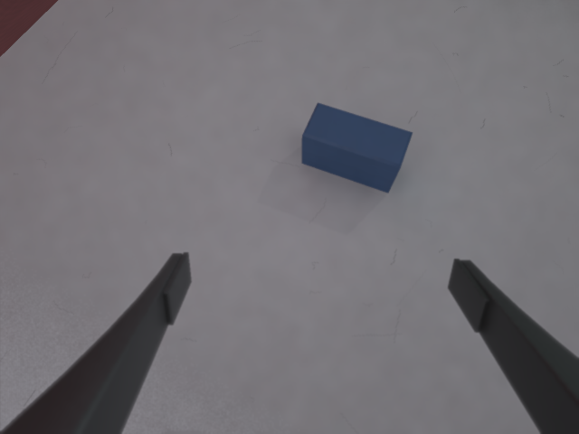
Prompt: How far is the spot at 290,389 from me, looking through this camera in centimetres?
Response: The depth of the spot at 290,389 is 17 centimeters.

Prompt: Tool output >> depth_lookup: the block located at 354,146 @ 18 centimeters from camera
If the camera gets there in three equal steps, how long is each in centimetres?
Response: That comes to 6 centimeters.

